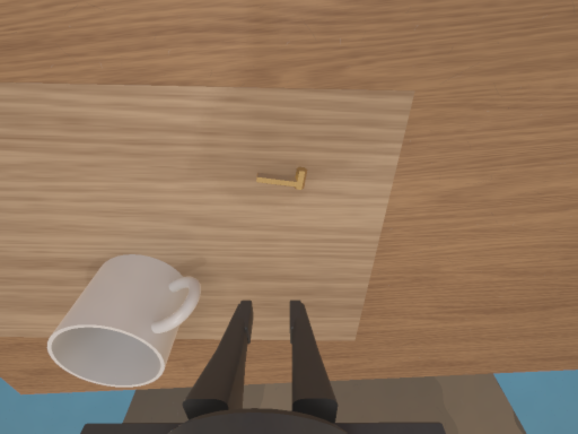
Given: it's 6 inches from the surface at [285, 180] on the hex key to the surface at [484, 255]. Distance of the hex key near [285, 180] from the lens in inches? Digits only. 6.7
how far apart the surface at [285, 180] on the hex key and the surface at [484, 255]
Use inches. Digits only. 6
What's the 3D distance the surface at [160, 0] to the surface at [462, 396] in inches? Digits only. 24.4
